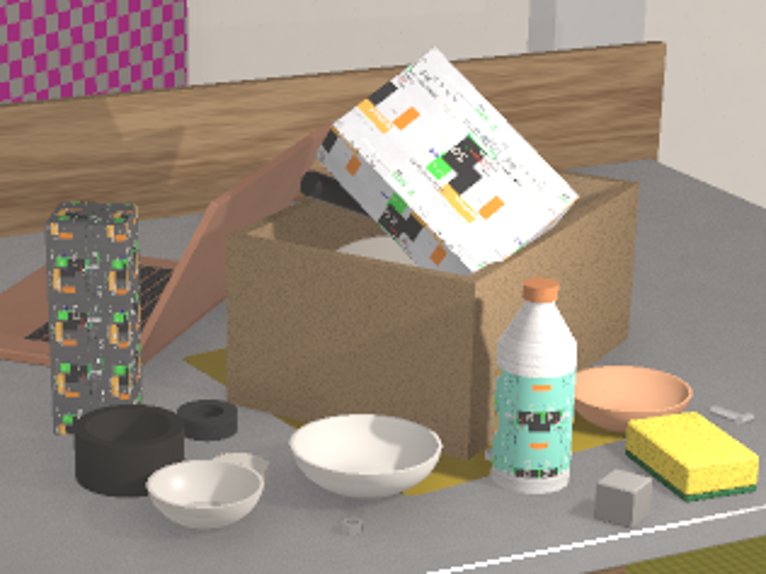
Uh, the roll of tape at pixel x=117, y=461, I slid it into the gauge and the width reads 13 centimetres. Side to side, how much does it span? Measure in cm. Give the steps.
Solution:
Physical size = 13.0 cm (your figure)
There's nothing to calculate: the width is 13.0 cm.
